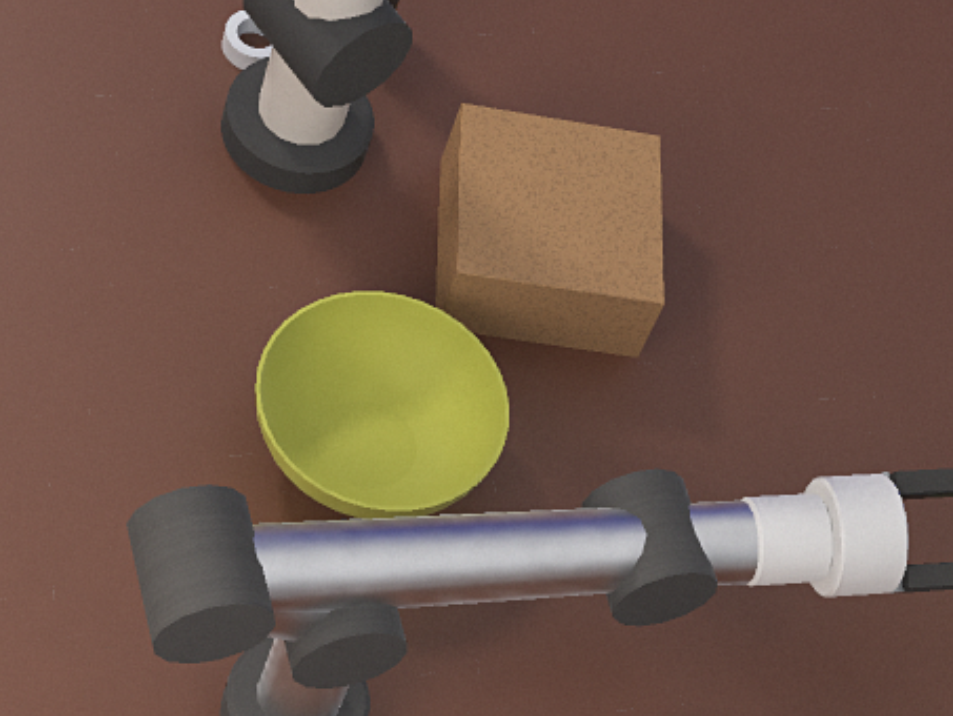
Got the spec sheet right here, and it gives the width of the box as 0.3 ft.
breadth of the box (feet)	0.3
